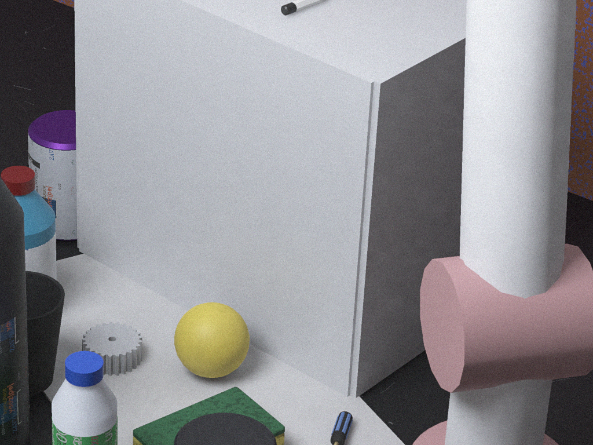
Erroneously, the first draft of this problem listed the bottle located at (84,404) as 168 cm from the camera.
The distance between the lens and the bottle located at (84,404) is 160 cm.
